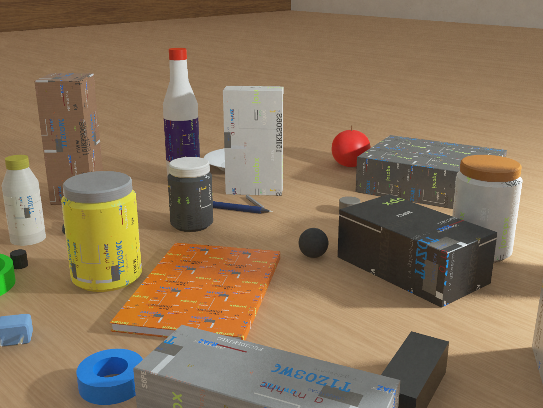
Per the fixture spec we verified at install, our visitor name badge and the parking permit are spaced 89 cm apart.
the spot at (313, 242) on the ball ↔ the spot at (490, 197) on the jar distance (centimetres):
23
